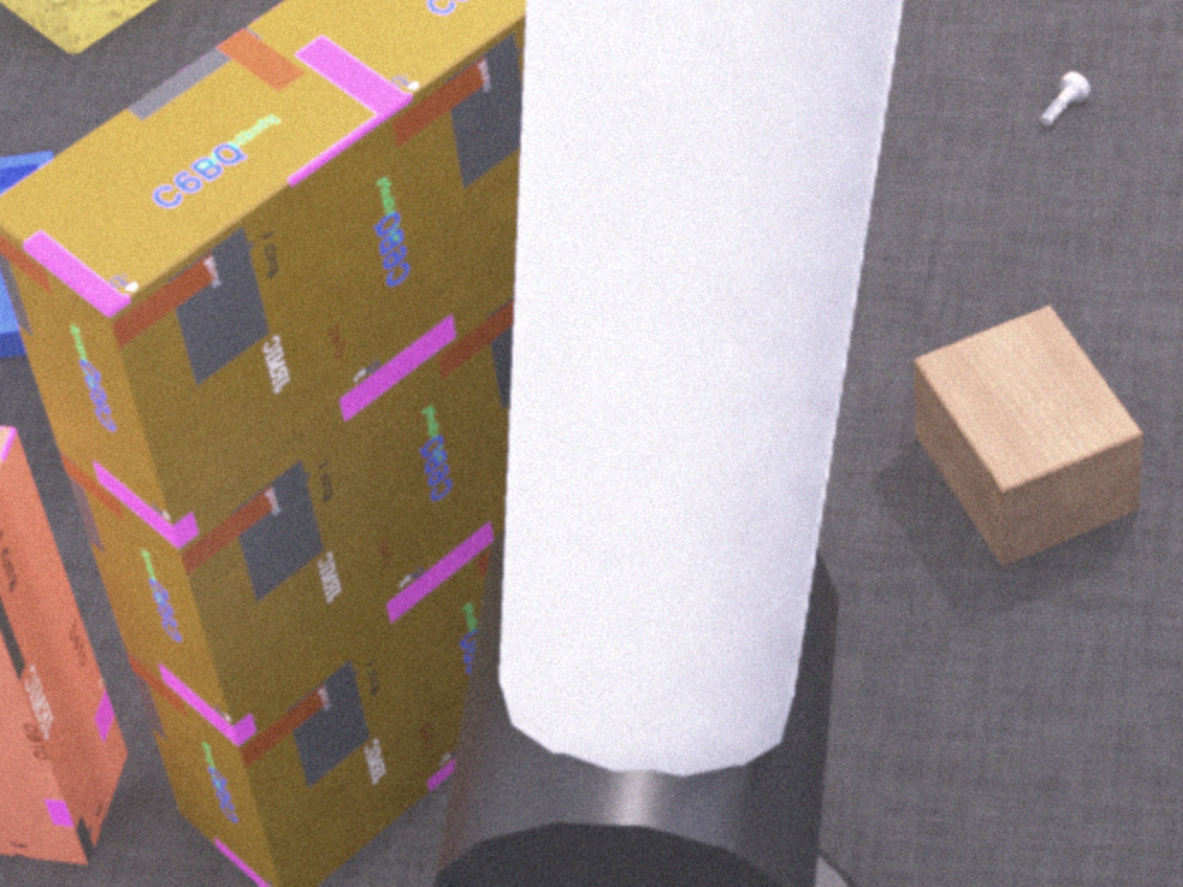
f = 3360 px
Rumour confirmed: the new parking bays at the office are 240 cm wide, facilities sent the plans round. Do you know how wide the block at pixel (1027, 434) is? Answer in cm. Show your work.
Distance from the camera ~ 120.9 cm
Endpoints: (949, 485), (1104, 383)
Size in pixels = sqrt((1104 - 949)**2 + (485 - 383)**2) = 186 px
Physical size = distance from the camera * size in pixels / focal length = 120.9 * 186 / 3360 = 6.7 cm
